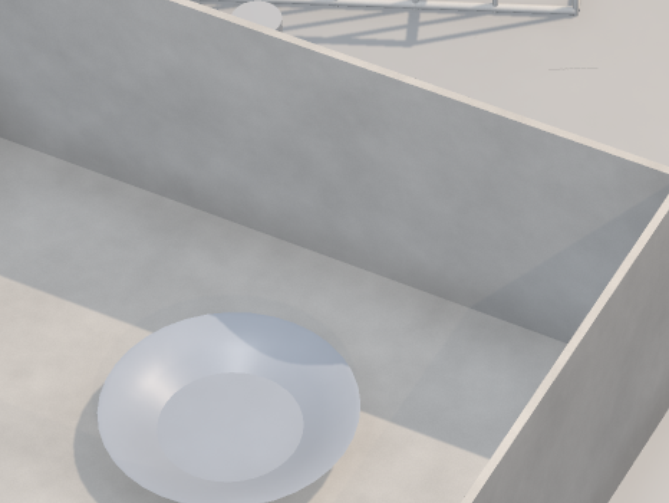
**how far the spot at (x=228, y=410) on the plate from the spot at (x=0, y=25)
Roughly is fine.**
The Euclidean distance from the spot at (x=228, y=410) on the plate to the spot at (x=0, y=25) measures 28 centimeters.

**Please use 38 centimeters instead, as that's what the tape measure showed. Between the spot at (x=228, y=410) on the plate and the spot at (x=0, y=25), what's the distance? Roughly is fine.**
Going straight from the spot at (x=228, y=410) on the plate to the spot at (x=0, y=25) covers 38 centimeters.

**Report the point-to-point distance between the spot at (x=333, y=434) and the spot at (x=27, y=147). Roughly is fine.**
Going straight from the spot at (x=333, y=434) to the spot at (x=27, y=147) covers 43 centimeters.

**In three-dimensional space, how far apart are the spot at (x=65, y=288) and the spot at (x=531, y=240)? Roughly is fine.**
The direct distance between the spot at (x=65, y=288) and the spot at (x=531, y=240) works out to 39 centimeters.

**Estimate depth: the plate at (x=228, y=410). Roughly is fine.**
In camera coordinates, the plate at (x=228, y=410) has a depth of 365 centimeters.

